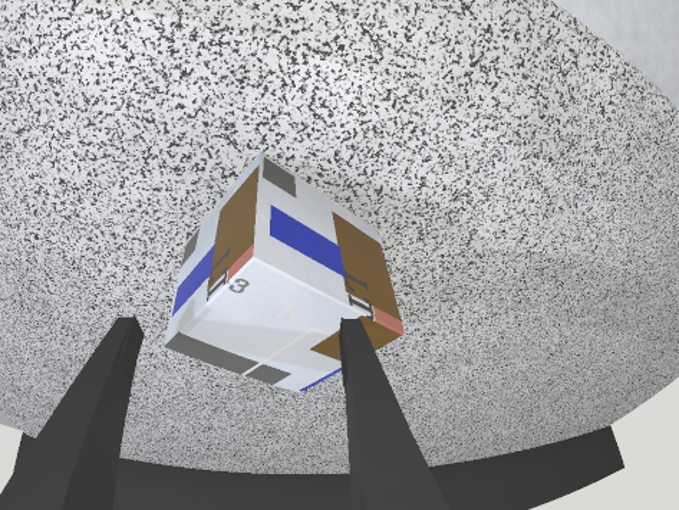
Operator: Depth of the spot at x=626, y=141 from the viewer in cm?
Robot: 17 cm
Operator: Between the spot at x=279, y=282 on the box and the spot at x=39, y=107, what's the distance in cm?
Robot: 13.2 cm
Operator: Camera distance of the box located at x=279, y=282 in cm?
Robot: 11.8 cm
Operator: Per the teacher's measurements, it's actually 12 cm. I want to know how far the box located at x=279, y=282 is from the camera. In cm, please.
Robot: 12 cm
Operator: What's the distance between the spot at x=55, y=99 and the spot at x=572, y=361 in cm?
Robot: 52.6 cm
